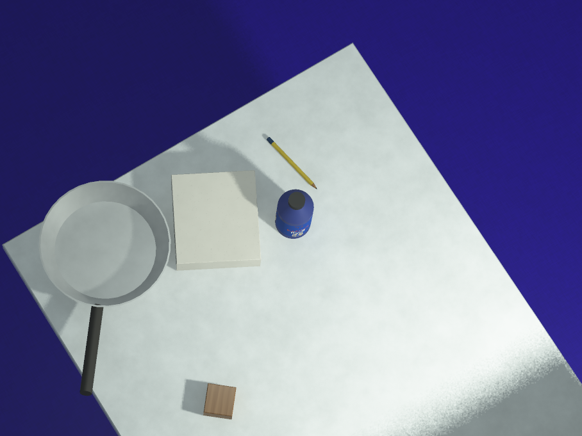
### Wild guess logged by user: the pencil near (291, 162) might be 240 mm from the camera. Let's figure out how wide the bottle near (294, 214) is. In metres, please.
0.06

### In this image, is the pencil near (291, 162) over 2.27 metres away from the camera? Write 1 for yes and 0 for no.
1

